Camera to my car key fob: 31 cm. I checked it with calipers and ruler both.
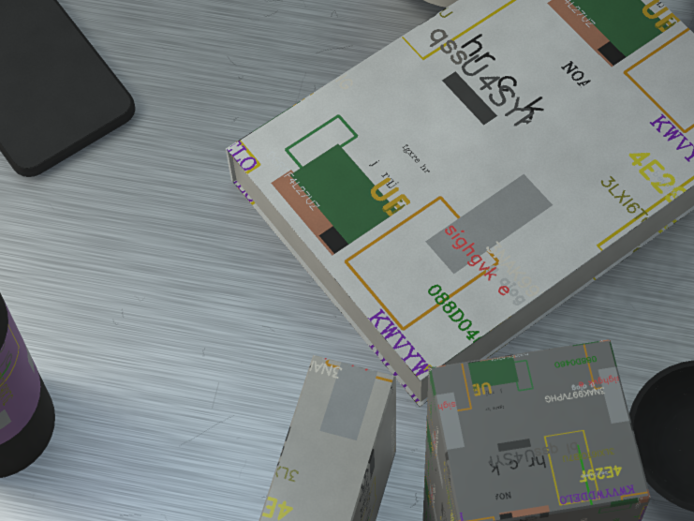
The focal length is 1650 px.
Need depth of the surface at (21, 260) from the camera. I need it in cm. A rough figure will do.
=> 89 cm
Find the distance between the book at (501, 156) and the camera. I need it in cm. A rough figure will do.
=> 87 cm
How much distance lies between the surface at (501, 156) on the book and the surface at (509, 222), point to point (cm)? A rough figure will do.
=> 4 cm
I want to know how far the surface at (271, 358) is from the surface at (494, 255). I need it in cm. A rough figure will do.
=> 13 cm
